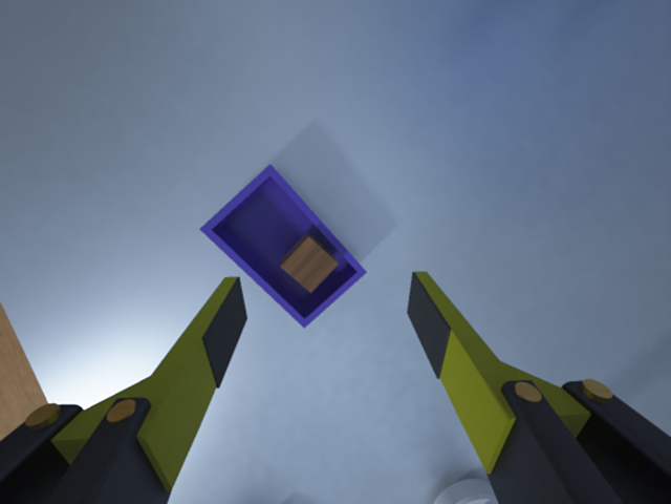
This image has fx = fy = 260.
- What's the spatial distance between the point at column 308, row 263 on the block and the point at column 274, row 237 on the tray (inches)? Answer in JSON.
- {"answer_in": 1.8}
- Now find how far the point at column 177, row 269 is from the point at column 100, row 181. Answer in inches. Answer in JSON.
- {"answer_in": 3.4}
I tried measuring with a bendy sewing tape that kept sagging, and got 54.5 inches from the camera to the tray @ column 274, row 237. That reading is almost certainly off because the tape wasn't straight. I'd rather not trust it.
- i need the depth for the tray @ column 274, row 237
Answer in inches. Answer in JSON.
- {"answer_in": 8.7}
